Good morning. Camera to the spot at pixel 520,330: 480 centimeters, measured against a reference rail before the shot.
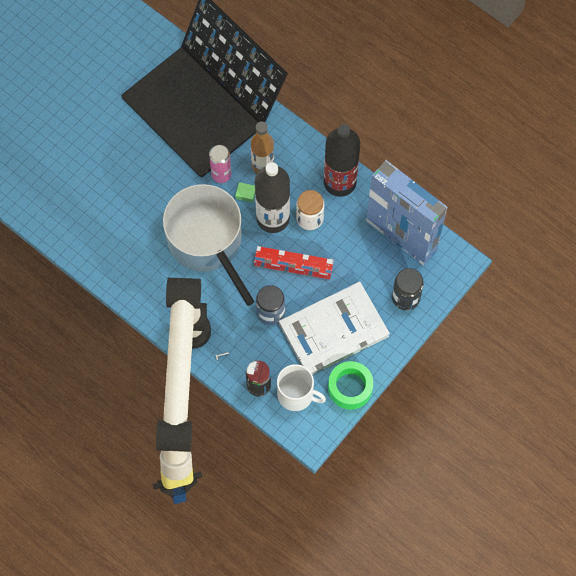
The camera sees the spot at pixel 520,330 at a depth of 480 centimeters.
